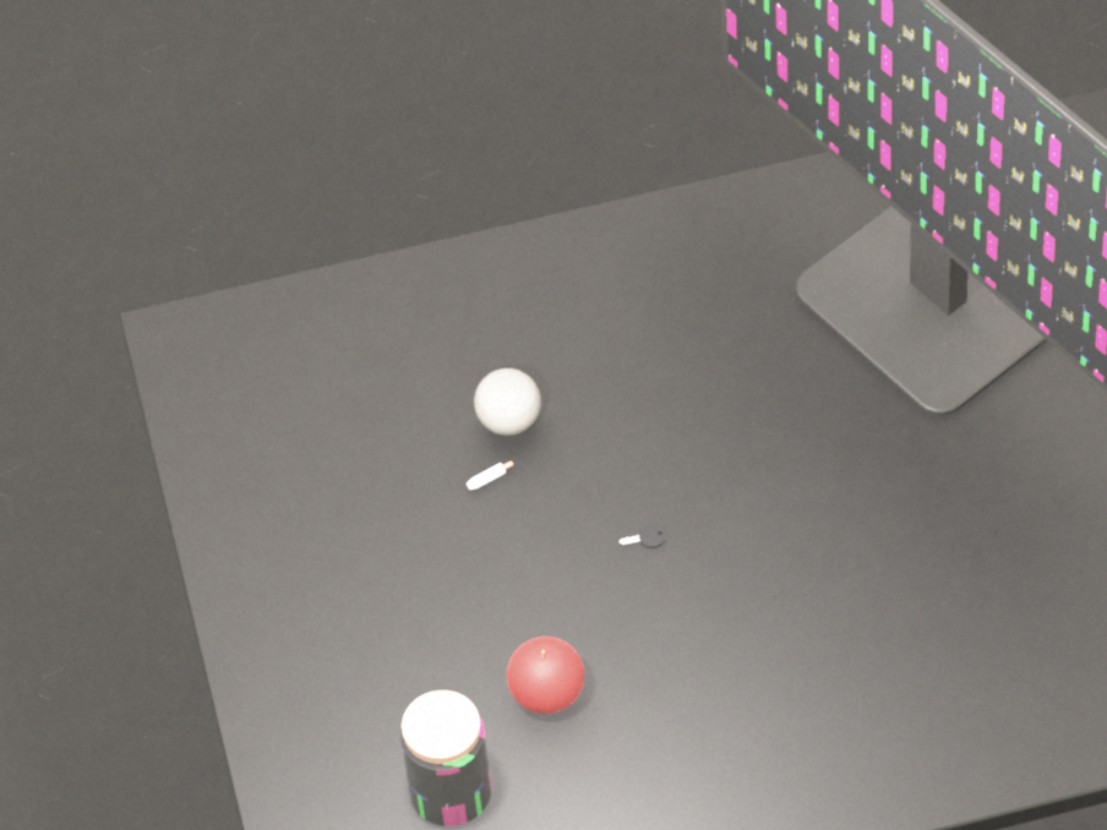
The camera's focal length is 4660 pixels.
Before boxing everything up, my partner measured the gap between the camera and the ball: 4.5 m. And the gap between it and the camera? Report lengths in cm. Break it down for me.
Distance = 450.0 cm (as stated)
There's nothing to calculate: the depth is 450.0 cm.
